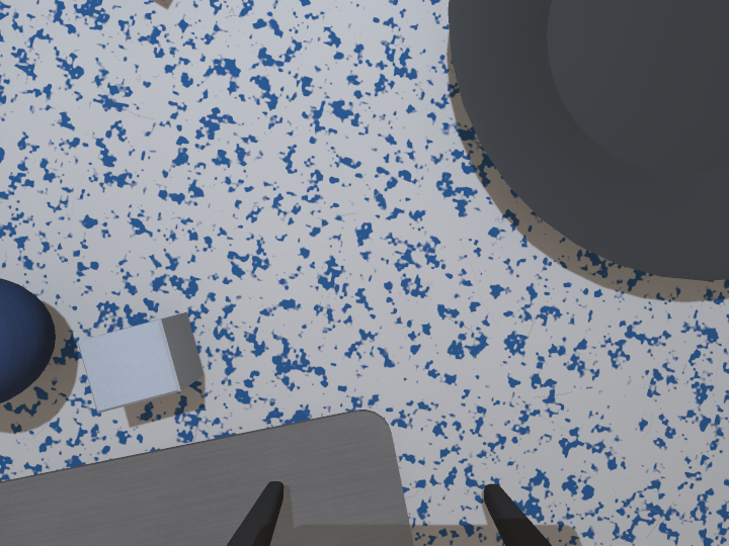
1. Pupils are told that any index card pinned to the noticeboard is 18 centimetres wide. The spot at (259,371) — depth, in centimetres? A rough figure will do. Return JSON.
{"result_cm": 15}
